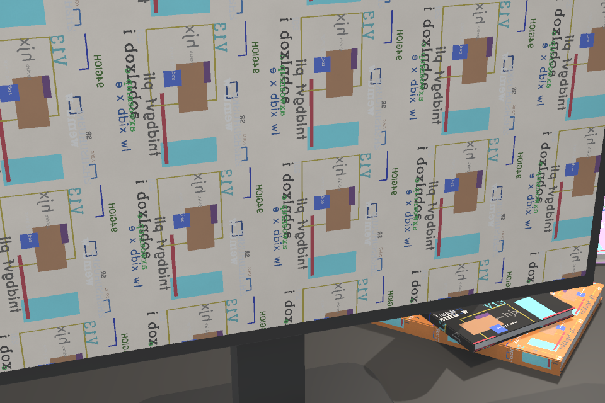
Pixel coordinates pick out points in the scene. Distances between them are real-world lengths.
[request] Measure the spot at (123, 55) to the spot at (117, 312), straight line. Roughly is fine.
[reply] 0.19 meters
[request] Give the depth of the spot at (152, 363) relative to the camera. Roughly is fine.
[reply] 0.89 meters
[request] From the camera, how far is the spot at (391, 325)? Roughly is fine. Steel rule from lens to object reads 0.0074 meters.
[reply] Roughly 0.94 meters. The 0.0074 meters figure must have the wrong number or unit.
